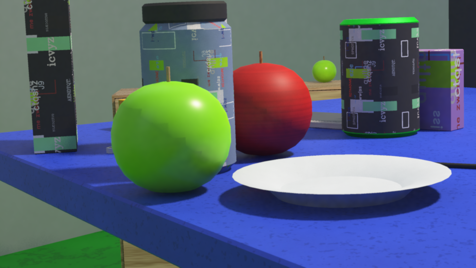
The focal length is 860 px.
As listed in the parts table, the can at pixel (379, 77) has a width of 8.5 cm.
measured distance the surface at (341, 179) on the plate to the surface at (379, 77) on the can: 26.3 cm
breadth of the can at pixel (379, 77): 8.5 cm
